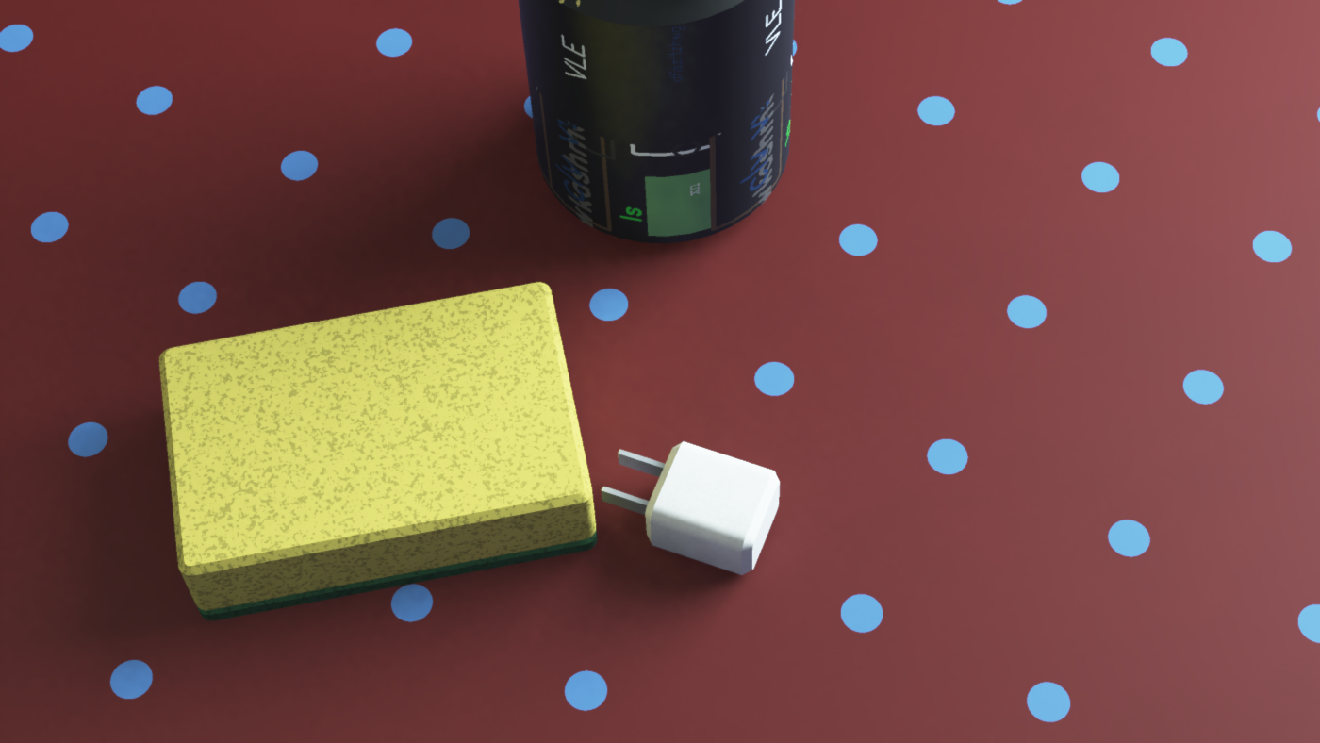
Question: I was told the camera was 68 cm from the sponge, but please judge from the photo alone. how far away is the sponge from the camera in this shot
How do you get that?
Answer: Physical size: about 11.2 cm
Edges: (171, 488), (575, 412)
Size in pixels = sqrt((575 - 171)^2 + (488 - 412)^2) = 411 px
Focal length: about 2230 px
Distance = focal length * physical size / size in pixels = 2230 * 11.2 / 411 = 60.8 cm
